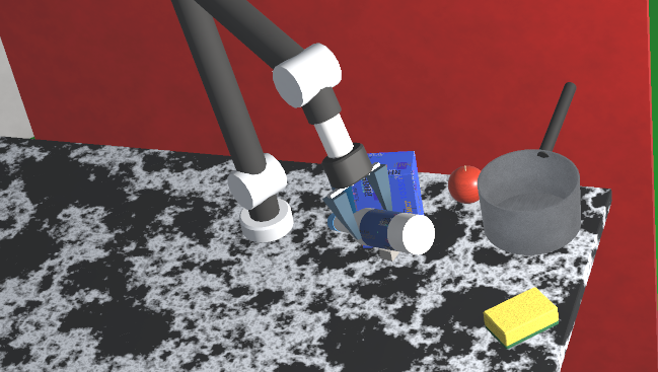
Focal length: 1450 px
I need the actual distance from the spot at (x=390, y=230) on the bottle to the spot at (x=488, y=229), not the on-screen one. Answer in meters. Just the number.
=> 0.31
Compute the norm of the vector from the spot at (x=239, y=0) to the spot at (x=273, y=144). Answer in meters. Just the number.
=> 0.94
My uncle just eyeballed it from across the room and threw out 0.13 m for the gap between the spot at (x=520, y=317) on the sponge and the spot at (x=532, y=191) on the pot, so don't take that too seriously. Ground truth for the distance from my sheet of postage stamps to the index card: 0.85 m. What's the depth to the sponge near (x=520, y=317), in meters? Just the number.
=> 2.25
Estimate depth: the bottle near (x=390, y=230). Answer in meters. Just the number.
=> 2.19
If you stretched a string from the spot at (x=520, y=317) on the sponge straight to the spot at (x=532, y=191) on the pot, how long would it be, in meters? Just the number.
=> 0.35
